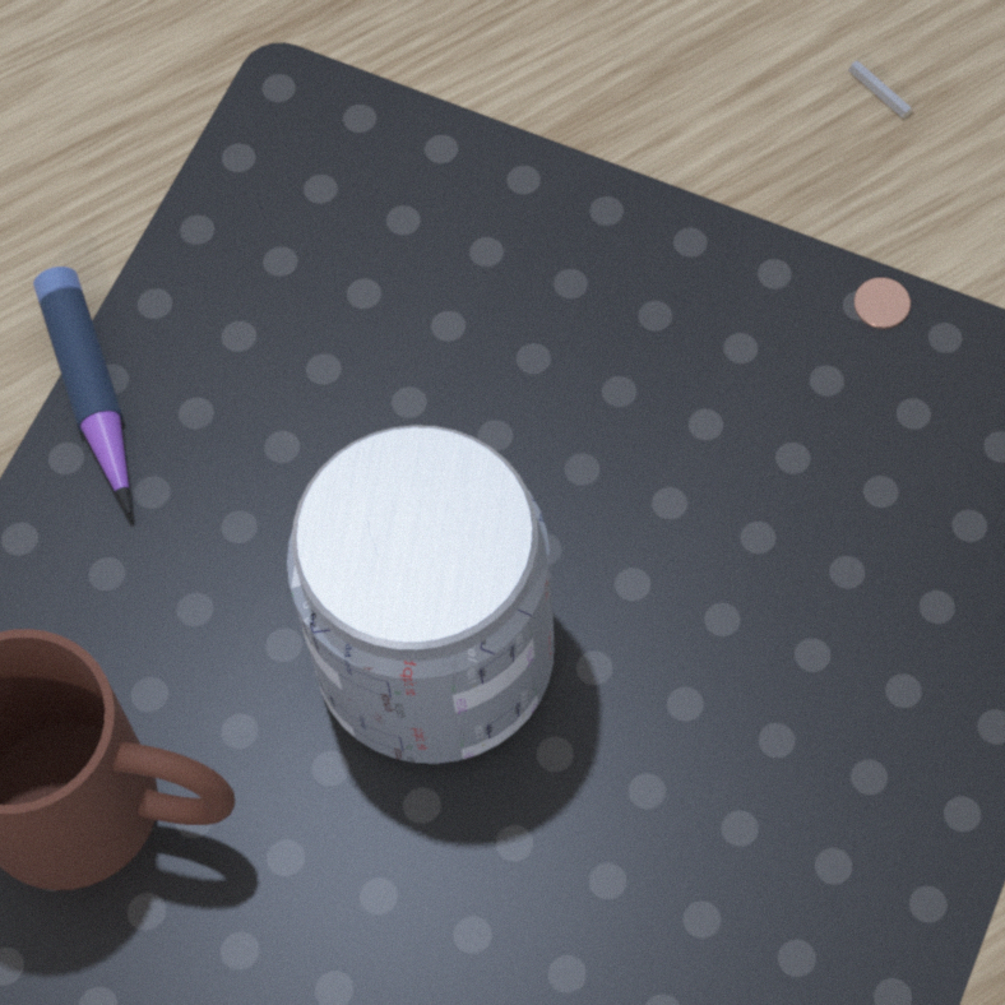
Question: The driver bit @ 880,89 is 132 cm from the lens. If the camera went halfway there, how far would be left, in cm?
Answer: 66 cm

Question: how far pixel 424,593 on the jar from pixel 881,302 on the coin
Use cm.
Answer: roughly 33.3 cm

